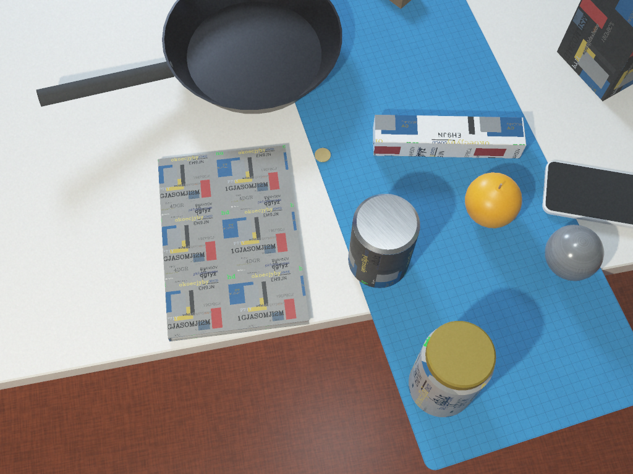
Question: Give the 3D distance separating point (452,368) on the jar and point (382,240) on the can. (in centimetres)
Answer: 16.1cm

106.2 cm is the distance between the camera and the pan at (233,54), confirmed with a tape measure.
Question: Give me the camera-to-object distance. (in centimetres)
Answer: 106.2cm

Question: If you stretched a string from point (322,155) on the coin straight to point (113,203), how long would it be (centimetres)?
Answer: 27.3cm

